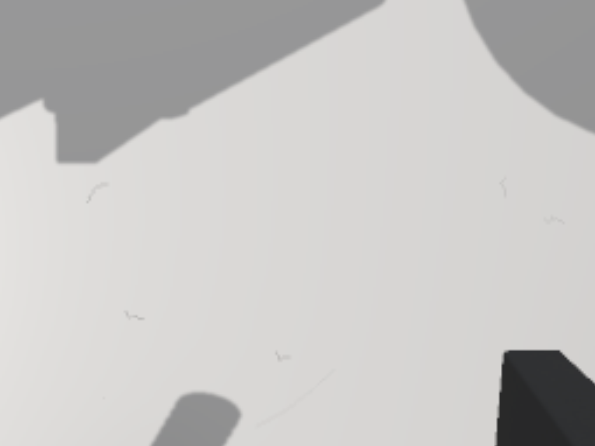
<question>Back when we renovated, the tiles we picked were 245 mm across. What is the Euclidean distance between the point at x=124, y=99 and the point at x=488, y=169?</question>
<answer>I'd say 66 mm.</answer>
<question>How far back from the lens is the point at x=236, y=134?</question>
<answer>Estimated at 190 mm.</answer>
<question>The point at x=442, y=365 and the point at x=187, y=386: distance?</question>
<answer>Somewhere around 48 mm.</answer>
